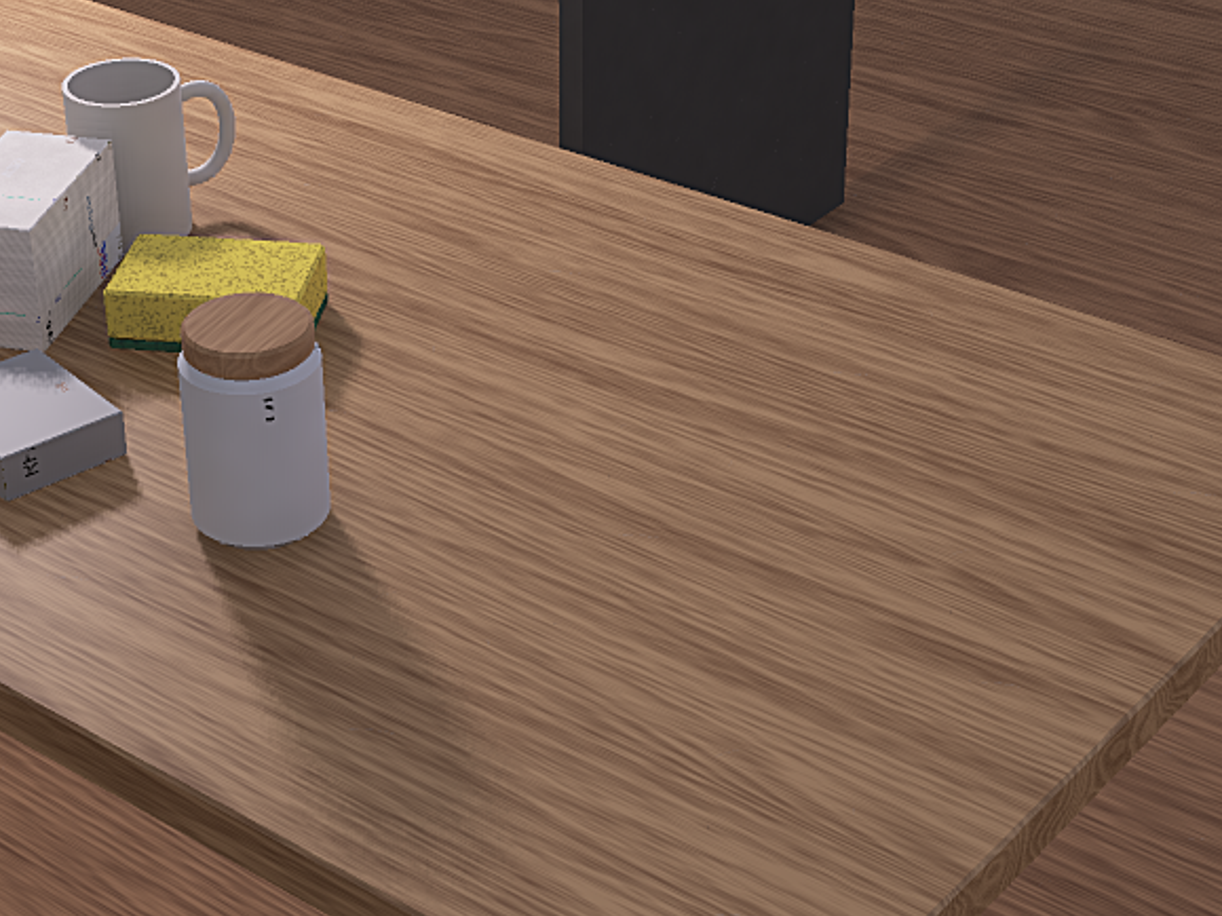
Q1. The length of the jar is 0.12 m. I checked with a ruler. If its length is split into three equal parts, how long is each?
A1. 0.04 m

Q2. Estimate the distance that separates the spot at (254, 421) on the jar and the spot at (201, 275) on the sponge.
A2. 0.23 m

